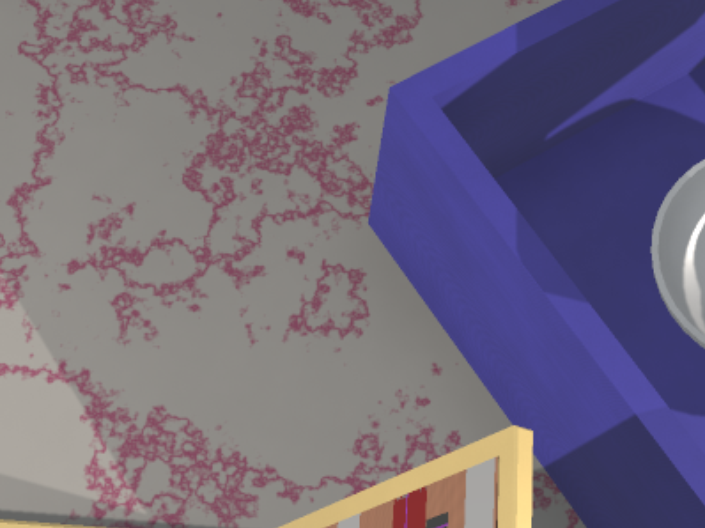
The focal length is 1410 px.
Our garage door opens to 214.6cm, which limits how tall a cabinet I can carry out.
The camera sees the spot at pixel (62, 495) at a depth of 62.9cm.
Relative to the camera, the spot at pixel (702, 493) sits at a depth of 52.1cm.
